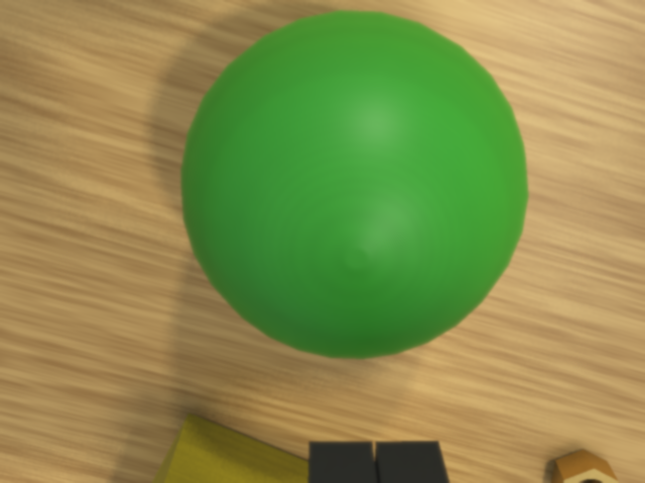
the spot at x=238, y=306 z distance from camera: 4.3 in
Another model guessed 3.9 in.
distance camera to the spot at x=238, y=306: 4.3 in
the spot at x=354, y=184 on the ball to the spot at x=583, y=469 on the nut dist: 5.5 in
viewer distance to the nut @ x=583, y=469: 7.2 in
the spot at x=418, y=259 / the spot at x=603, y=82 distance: 3.3 in
